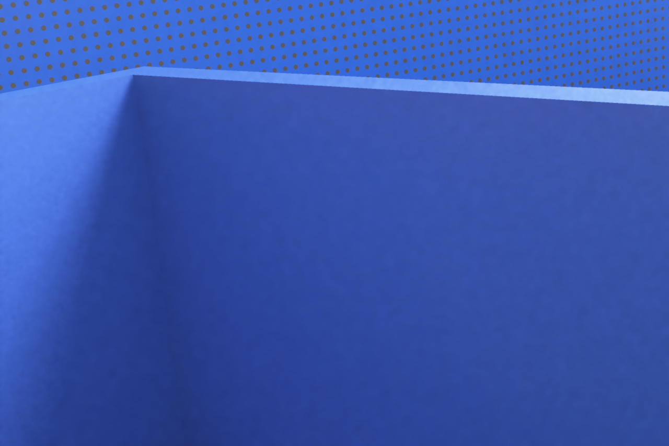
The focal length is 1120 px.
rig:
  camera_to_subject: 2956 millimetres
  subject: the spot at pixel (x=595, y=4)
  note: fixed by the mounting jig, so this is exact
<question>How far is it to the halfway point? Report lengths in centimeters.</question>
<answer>That comes to 147.8cm.</answer>
